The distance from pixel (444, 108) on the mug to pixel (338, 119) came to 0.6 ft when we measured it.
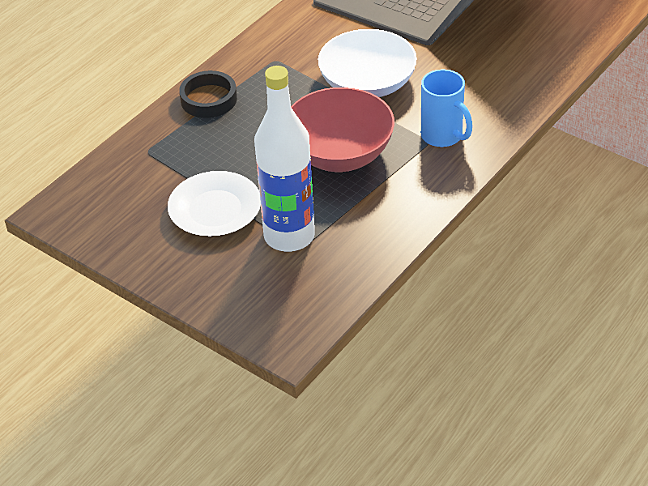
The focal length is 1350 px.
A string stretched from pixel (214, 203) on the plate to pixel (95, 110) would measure 4.1 ft.
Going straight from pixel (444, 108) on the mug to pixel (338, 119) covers 0.6 ft.
